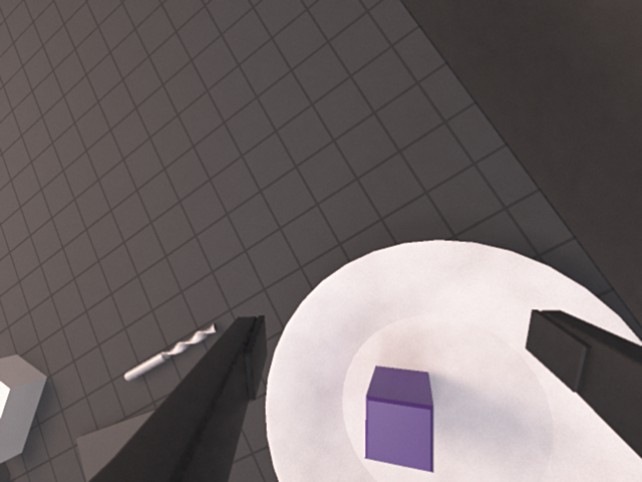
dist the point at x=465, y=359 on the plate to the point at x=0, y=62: 496 millimeters.
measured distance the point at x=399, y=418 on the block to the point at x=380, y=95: 184 millimeters.
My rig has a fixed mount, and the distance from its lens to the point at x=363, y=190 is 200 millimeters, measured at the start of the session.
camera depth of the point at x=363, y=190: 200 millimeters.
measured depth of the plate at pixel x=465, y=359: 174 millimeters.
